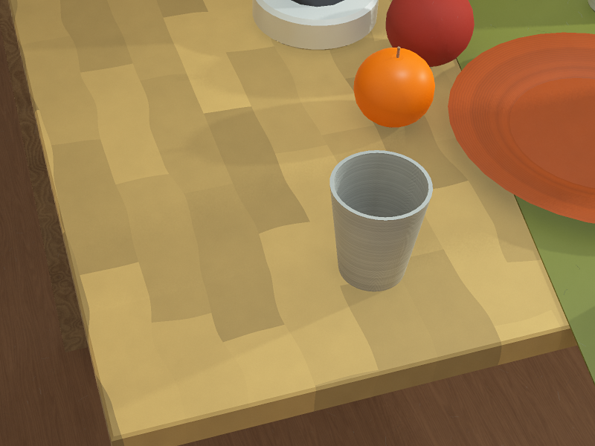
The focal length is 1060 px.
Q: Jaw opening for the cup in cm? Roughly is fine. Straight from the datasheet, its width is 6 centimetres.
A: The cup measures 6 centimetres across.
